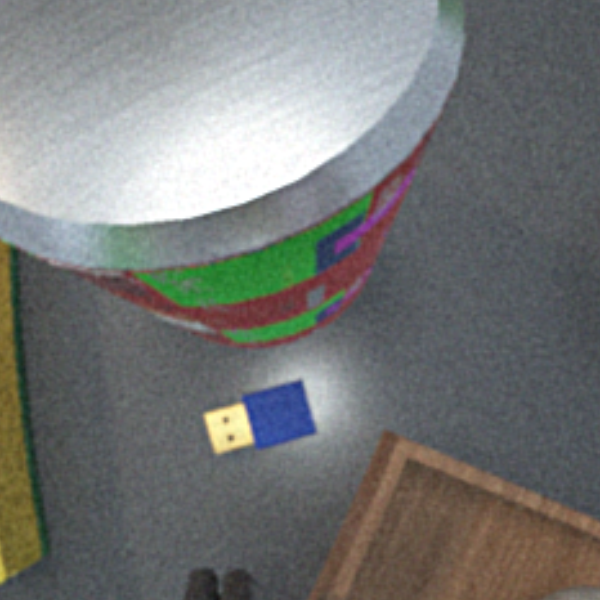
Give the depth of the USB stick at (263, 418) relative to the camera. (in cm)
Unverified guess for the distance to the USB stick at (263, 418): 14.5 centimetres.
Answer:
about 14.9 centimetres
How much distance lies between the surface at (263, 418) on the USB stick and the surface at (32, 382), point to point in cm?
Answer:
about 7.9 centimetres
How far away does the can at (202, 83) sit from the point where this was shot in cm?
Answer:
about 5.6 centimetres
